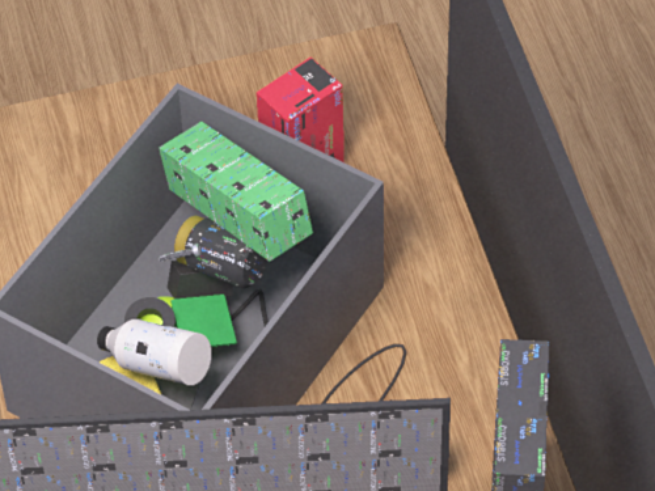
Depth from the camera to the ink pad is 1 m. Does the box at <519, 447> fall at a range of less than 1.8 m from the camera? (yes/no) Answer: No
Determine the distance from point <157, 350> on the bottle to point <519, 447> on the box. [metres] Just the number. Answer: 0.5
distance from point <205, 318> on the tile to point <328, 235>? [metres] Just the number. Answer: 0.2
